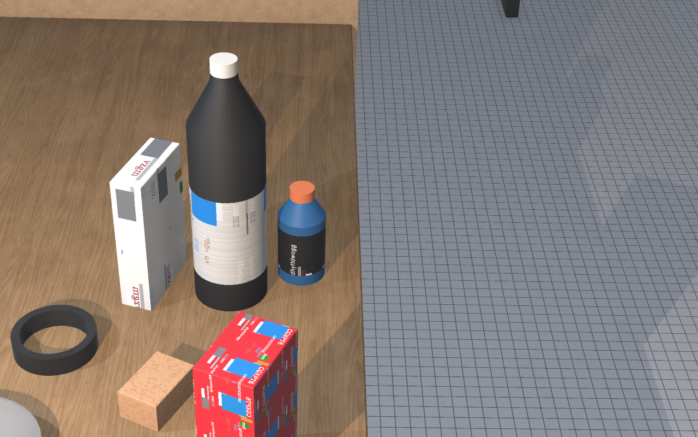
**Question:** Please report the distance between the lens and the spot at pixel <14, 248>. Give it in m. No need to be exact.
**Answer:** I'd estimate 1.5m.

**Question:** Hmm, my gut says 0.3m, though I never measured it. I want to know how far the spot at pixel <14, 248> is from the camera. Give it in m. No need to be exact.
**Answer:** 1.5m, roughly.

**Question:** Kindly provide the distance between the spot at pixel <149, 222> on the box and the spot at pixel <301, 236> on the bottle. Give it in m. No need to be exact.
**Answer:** It comes to 0.2m.

